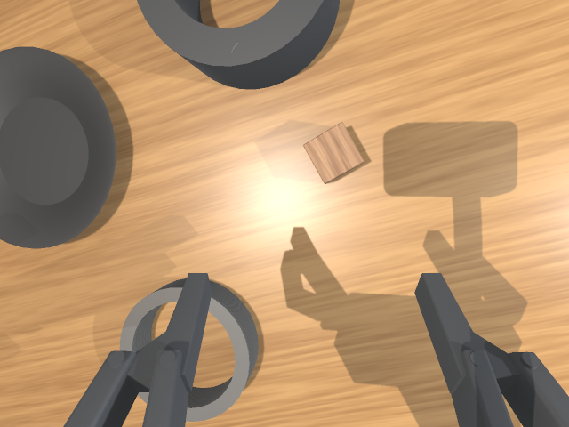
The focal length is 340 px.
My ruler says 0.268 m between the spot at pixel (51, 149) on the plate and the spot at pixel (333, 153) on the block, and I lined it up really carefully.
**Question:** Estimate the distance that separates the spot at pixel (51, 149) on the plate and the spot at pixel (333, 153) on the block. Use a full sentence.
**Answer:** From the spot at pixel (51, 149) on the plate to the spot at pixel (333, 153) on the block it is 0.268 m.

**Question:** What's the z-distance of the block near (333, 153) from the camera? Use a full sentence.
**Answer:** In camera coordinates, the block near (333, 153) has a depth of 0.25 m.

